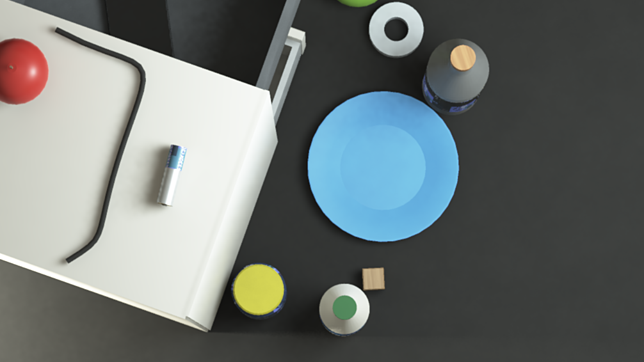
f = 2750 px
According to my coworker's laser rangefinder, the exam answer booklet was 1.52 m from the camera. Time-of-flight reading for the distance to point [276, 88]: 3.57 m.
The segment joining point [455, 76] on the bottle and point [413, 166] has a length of 0.25 m.
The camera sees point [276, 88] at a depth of 3.57 m.
